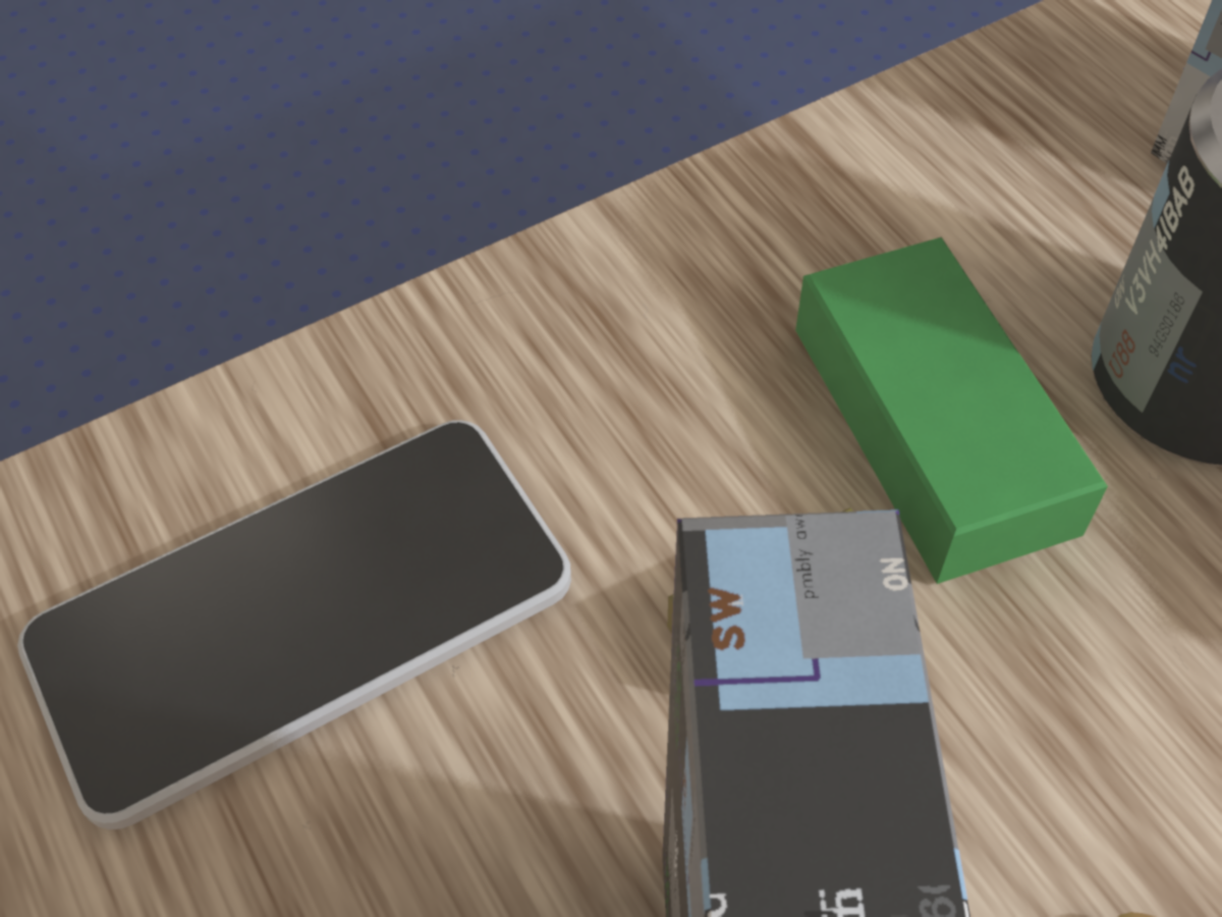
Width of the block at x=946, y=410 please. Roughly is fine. ~6 cm
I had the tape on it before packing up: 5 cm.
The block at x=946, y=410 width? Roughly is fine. 5 cm
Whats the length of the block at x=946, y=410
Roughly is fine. ~10 cm
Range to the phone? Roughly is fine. ~37 cm
